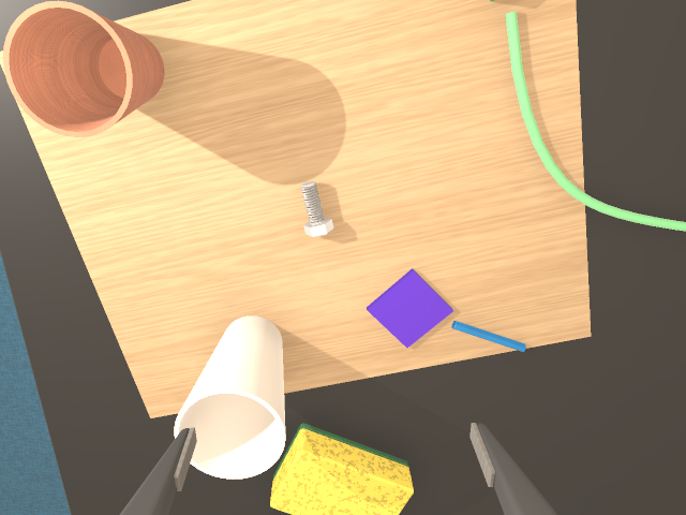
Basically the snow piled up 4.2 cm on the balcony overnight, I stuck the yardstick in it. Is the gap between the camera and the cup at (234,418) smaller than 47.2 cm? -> Yep
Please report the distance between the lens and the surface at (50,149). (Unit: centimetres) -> Approx. 36.3 cm
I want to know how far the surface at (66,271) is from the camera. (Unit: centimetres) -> Approx. 39.8 cm
